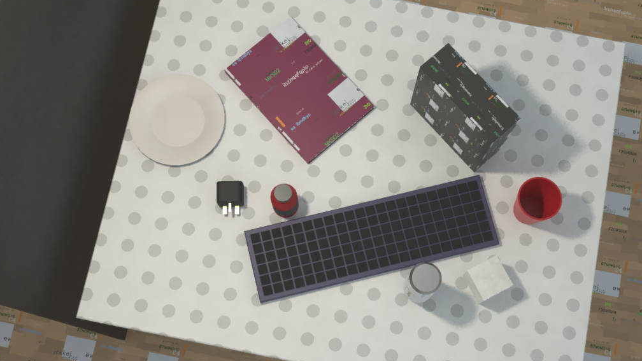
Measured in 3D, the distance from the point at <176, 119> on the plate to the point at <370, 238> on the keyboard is 0.42 meters.
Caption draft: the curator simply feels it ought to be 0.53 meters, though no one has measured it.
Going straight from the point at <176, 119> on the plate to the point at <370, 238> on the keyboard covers 0.42 meters.
